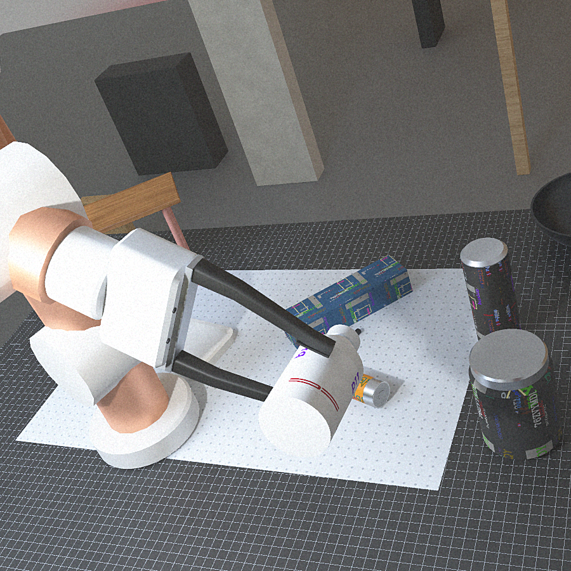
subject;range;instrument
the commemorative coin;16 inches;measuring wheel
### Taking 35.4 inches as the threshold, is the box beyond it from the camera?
Yes

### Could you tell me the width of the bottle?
Looks like 2.2 inches.

